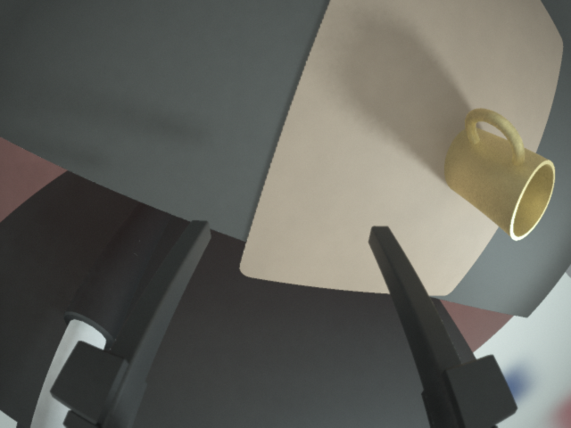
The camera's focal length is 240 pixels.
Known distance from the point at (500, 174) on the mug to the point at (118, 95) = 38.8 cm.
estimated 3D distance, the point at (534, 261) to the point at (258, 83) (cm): 92.8
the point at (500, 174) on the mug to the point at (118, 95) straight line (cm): 38.8
